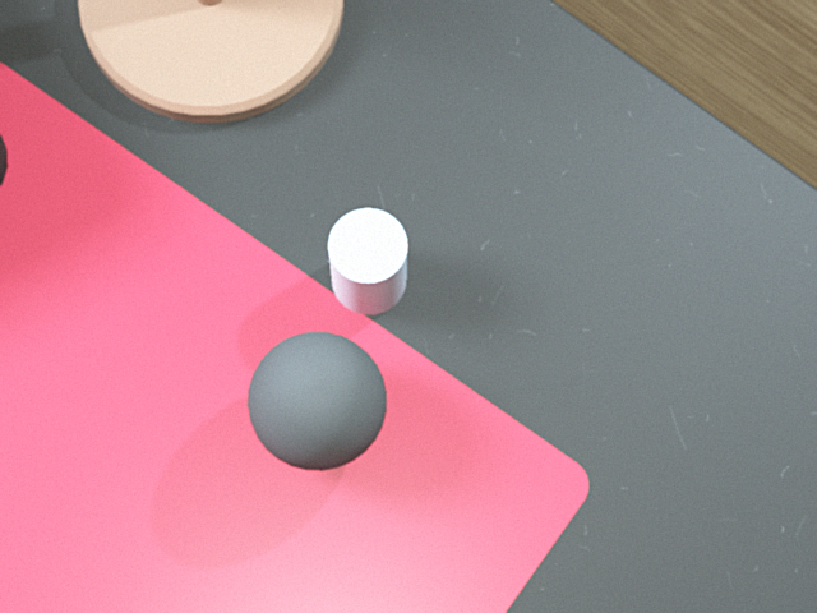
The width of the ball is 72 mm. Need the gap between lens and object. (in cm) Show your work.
Real size = 7.2 cm (as stated)
Opposite edges: (248, 401), (386, 401)
Size in pixels = 386 - 248 = 138 px
Focal length ≈ 1760 px
Depth = focal length · real size / size in pixels = 1760 · 7.2 / 138 = 91.8 cm
